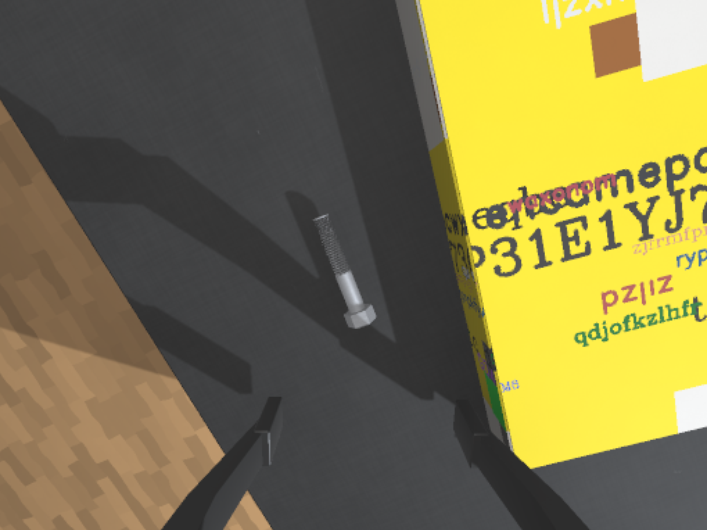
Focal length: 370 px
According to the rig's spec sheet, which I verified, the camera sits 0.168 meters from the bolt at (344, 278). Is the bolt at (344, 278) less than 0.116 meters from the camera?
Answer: No
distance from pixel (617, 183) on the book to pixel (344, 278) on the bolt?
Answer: 0.114 meters
